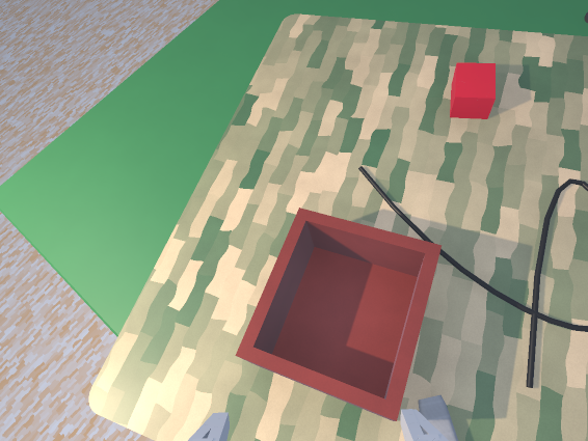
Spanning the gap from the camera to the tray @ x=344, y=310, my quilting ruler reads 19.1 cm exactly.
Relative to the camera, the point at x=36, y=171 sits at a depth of 28 cm.
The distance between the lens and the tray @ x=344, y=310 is 19.1 cm.
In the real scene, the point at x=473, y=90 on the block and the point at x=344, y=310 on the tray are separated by 14.9 cm, point to point.
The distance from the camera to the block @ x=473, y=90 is 22.2 cm.
